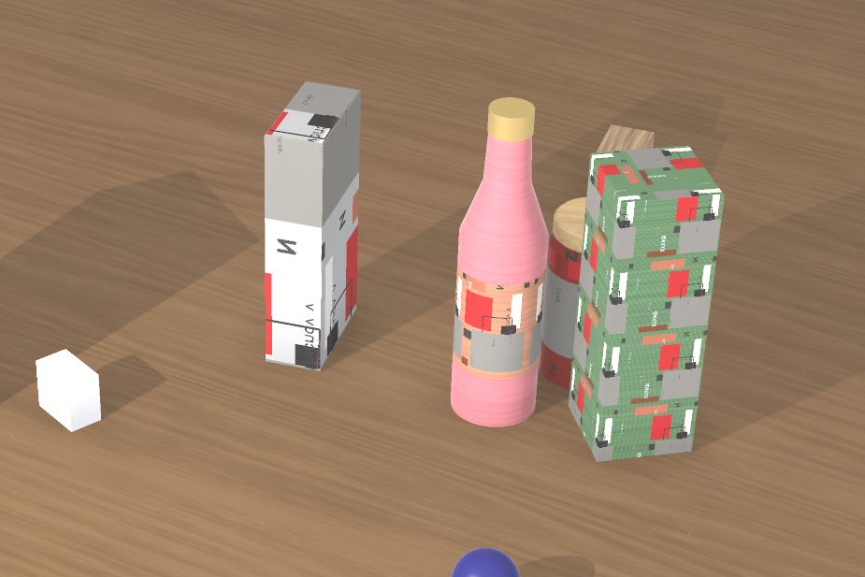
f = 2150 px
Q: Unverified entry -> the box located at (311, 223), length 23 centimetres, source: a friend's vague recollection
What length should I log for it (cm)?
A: 20 centimetres
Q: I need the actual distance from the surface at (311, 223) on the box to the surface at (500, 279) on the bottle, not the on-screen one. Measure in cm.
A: 14 centimetres
